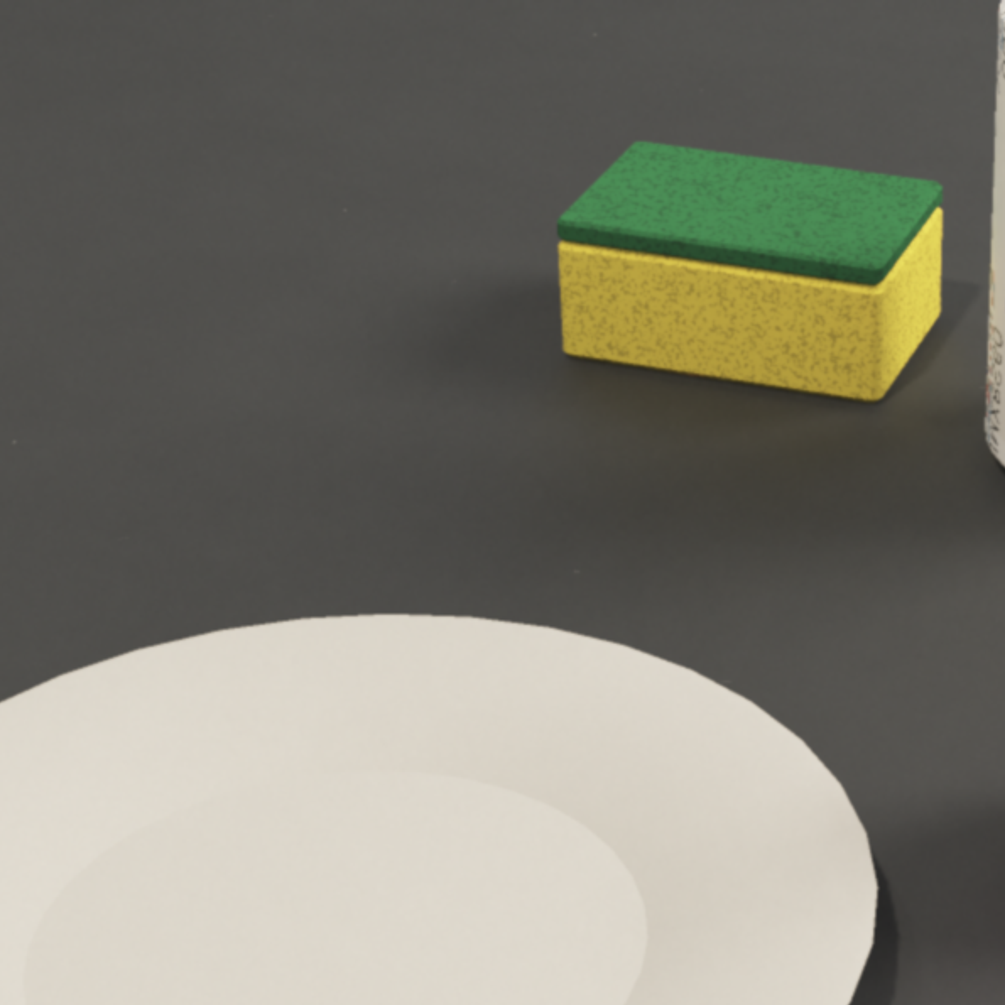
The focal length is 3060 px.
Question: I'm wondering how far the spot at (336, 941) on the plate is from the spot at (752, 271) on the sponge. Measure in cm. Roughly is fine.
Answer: 26

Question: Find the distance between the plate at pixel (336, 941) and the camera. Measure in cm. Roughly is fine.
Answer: 60

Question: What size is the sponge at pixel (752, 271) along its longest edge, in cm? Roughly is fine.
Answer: 10

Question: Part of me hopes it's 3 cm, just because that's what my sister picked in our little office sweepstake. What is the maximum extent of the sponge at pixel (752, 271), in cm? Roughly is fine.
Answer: 10

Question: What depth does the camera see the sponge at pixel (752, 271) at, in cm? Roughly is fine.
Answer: 79

